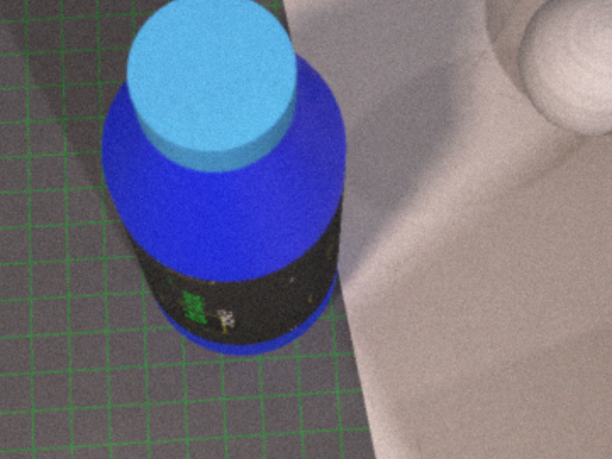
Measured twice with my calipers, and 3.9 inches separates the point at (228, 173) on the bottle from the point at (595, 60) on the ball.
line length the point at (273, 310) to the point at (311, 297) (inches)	0.5
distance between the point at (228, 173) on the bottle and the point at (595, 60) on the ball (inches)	3.9
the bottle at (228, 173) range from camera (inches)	8.6
